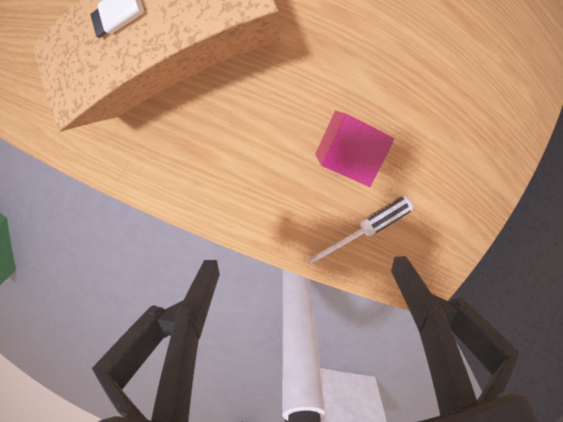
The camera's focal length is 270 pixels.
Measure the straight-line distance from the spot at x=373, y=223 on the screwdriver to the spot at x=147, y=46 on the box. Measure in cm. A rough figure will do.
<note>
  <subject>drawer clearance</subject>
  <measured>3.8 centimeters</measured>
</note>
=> 25 centimeters.
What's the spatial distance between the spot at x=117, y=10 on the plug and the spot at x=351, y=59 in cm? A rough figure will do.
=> 19 centimeters.
